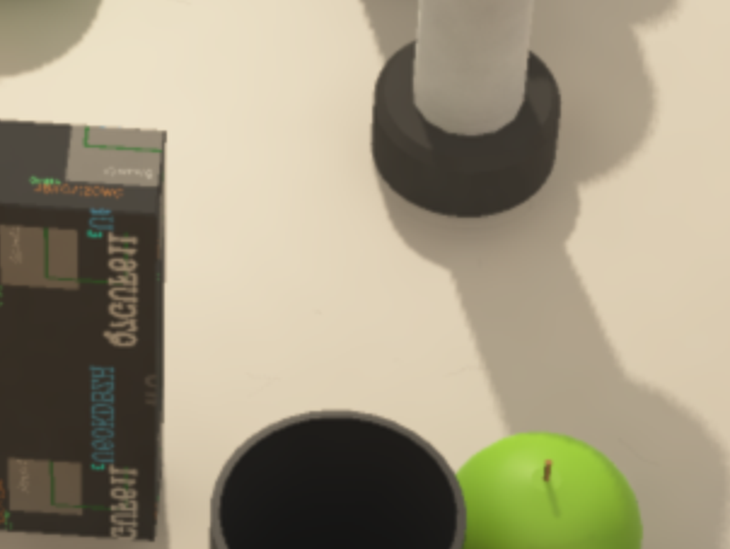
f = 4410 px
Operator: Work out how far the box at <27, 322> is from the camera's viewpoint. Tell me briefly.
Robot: Somewhere near 1.5 m.
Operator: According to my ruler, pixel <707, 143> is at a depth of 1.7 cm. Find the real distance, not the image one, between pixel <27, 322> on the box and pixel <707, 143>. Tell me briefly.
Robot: It comes to 0.34 m.
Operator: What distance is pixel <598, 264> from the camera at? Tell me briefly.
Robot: Somewhere near 1.68 m.
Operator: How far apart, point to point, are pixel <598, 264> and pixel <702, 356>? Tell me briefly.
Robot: Around 0.06 m.
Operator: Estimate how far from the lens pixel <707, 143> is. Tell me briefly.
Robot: About 1.72 m, going by the photo. Is 1.7 cm a typo?
